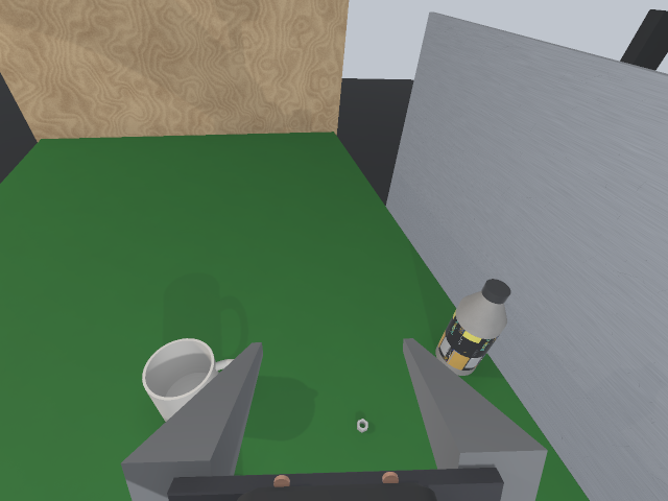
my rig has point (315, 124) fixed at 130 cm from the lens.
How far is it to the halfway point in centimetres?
65 cm
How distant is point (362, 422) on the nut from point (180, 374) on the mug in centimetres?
28.9 cm
